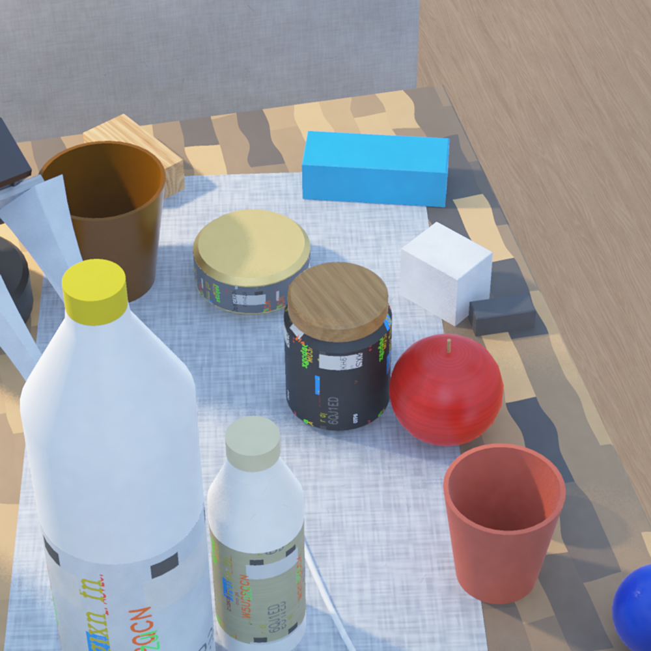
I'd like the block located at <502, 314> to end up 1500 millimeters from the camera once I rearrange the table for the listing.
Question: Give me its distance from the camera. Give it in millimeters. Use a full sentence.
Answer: The camera is separated from the block located at <502, 314> by 1261 millimeters.

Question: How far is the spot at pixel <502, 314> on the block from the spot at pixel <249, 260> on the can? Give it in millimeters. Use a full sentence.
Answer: In the real scene, the spot at pixel <502, 314> on the block and the spot at pixel <249, 260> on the can are separated by 183 millimeters, point to point.

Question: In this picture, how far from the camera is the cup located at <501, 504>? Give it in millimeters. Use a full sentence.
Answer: Along the camera's viewing axis, the cup located at <501, 504> is 1110 millimeters out.

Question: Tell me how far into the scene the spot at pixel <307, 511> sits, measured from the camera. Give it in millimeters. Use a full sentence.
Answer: Seen from the camera, the spot at pixel <307, 511> lies at a depth of 1151 millimeters.

